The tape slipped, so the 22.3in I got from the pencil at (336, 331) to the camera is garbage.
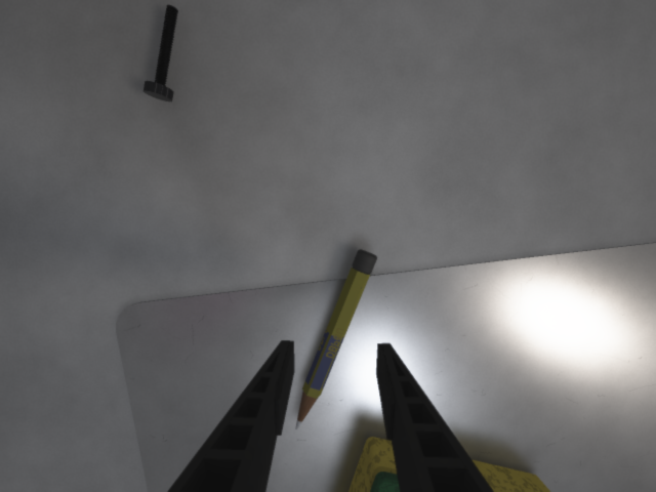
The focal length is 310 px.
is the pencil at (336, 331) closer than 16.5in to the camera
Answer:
Yes.
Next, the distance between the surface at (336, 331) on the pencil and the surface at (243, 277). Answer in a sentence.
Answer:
The vector from the surface at (336, 331) on the pencil to the surface at (243, 277) has a length of 2.2in.
